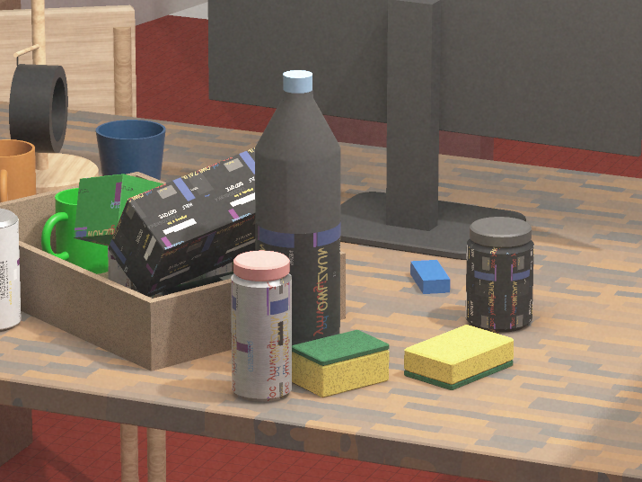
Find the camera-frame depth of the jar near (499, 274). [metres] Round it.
Around 3.6 m.
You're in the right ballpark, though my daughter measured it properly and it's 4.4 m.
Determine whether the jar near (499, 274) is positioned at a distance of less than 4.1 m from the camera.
No.
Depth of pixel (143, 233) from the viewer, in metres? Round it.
Around 4.3 m.
